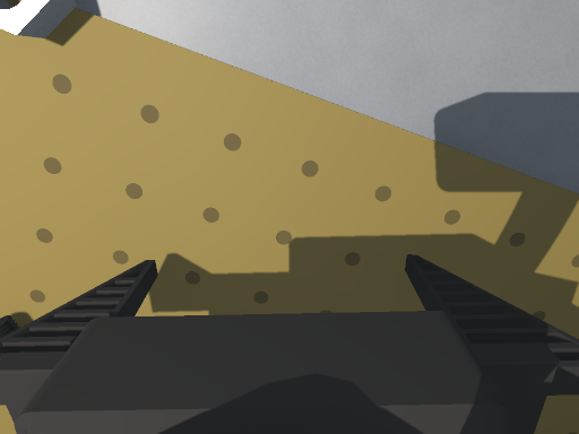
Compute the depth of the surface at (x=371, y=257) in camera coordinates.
about 5.8 inches
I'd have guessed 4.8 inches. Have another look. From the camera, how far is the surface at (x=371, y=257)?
about 5.8 inches
